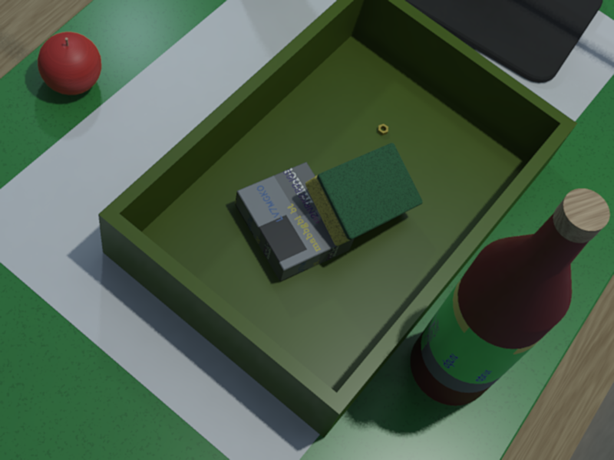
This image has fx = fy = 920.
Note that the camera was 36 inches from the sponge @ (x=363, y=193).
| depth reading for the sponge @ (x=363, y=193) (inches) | 36 |
